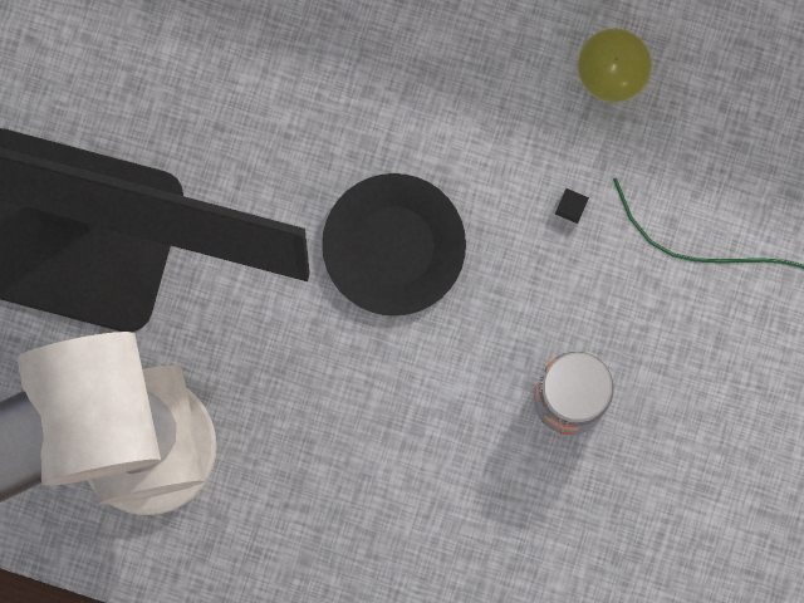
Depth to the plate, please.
Close to 3.79 meters.
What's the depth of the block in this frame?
Its depth is about 3.77 meters.
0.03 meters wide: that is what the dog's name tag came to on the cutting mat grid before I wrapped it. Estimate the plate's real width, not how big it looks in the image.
It's about 0.14 meters across.
